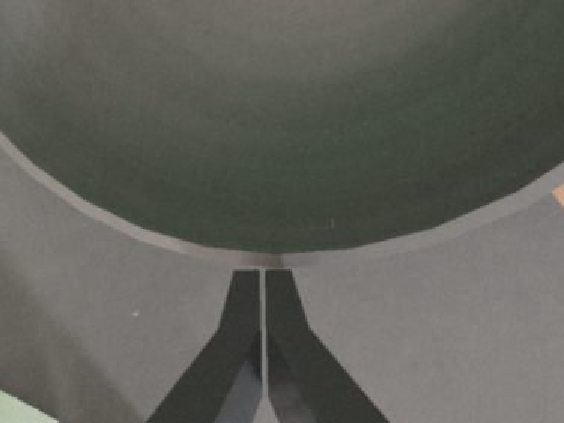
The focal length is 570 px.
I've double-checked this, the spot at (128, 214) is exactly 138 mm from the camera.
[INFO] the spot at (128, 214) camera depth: 138 mm
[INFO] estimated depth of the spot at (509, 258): 160 mm
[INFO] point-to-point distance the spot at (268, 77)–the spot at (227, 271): 67 mm
